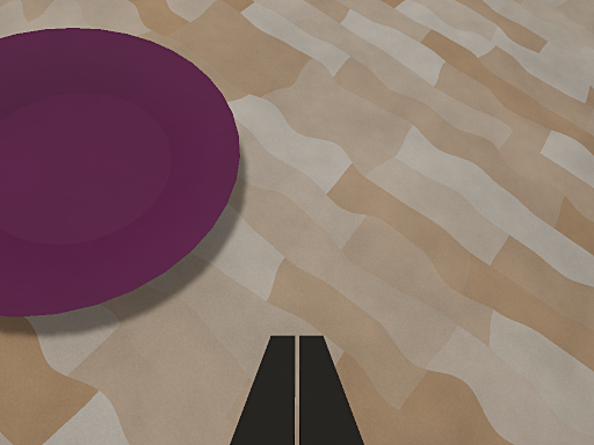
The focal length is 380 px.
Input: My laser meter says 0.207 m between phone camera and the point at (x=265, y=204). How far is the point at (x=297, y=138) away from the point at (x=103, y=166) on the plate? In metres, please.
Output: 0.108
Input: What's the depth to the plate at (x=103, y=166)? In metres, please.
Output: 0.198
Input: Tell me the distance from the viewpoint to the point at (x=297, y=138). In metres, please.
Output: 0.231
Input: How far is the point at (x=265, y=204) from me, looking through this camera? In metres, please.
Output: 0.207
